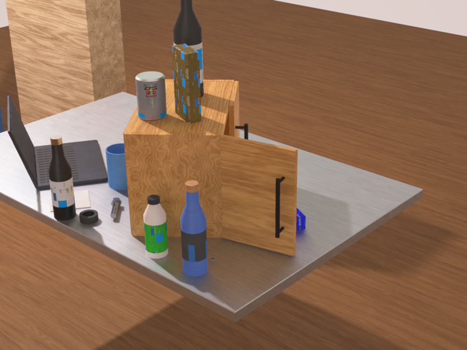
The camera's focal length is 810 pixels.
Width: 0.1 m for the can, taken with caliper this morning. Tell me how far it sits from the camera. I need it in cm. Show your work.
Real size ≈ 10.0 cm (from the question)
Edge pixels: (136, 96), (165, 95)
Apparent size = √((165 − 136)² + (96 − 95)²) = 29 px
Depth = focal length × real size / apparent size = 810 × 10.0 / 29 = 279.3 cm
